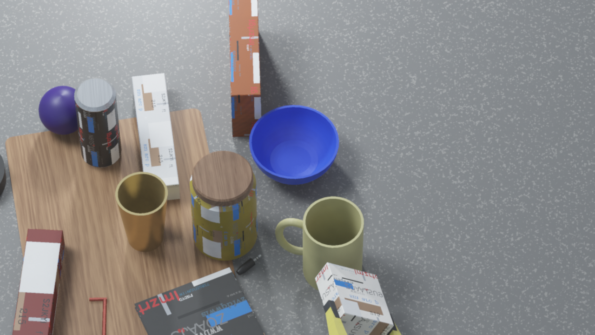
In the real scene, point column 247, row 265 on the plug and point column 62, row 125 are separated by 31 cm, point to point.
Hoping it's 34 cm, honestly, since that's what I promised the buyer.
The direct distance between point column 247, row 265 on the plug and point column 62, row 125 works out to 31 cm.
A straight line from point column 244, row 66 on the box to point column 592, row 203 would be 49 cm long.
